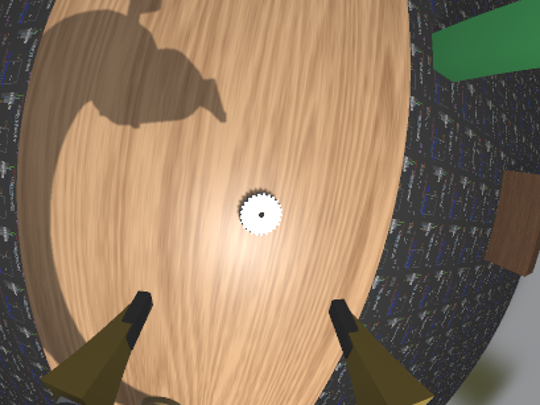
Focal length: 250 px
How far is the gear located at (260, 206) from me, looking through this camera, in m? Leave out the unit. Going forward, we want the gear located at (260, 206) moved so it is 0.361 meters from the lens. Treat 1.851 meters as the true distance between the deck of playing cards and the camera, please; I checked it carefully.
0.319
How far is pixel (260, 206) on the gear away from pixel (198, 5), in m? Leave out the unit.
0.288
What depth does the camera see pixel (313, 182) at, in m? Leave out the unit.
0.345
